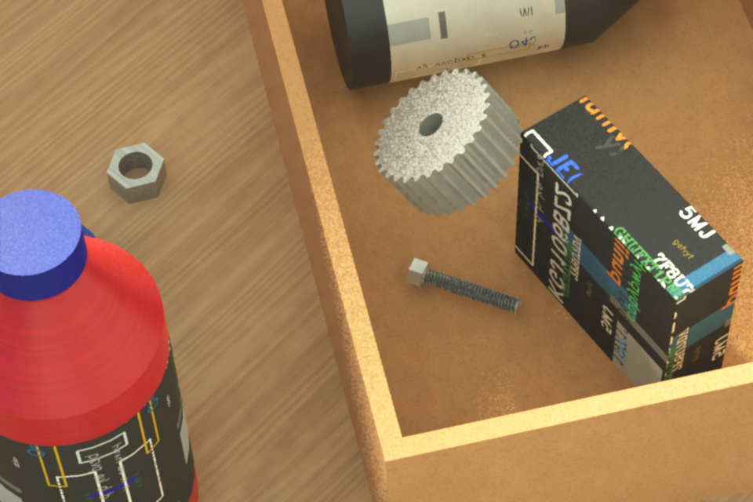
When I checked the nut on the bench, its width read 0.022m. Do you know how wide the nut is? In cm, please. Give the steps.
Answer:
True size ≈ 2.2 cm (given)
No estimate is needed, so the answer is 2.2 cm.
